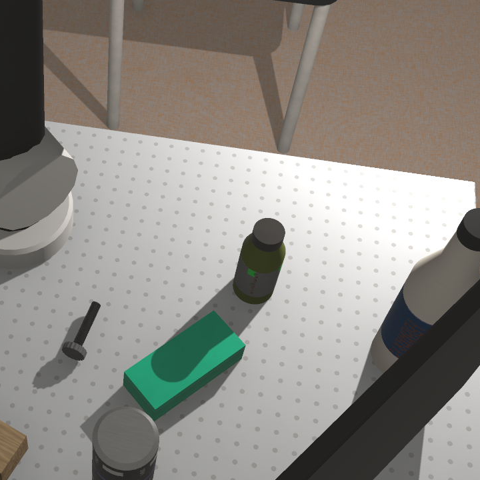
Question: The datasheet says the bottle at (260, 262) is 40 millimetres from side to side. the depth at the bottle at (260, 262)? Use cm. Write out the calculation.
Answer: Actual size = 4.0 cm (as stated)
Edges: (240, 255), (280, 266)
Size in pixels = √((280 − 240)² + (266 − 255)²) = 41 px
Focal length ≈ 950 px
Distance from the camera = focal length × actual size ÷ size in pixels = 950 × 4.0 ÷ 41 = 92.7 cm
